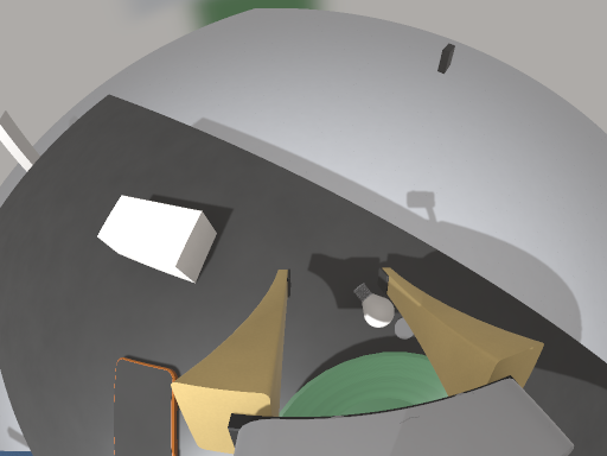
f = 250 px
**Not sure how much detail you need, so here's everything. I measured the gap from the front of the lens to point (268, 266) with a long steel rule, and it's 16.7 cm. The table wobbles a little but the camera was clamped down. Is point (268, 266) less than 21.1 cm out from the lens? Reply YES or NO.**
YES

